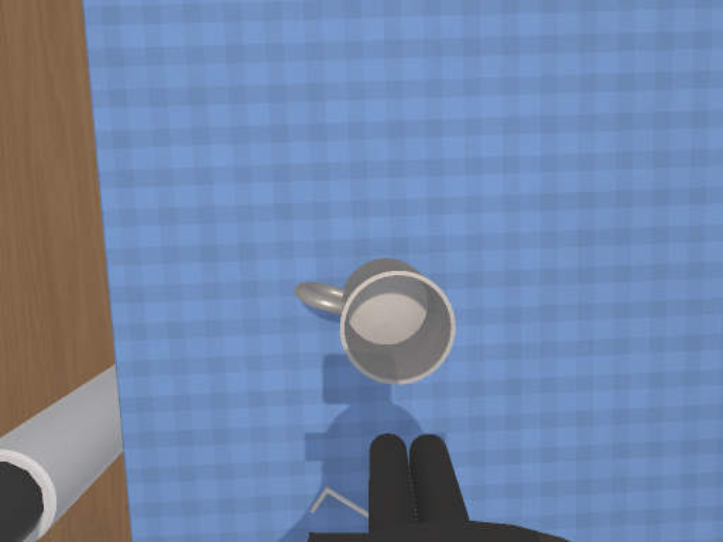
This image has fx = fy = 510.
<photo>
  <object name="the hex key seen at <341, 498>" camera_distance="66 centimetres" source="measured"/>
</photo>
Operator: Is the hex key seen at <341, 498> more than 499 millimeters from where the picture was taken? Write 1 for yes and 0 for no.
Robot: 1
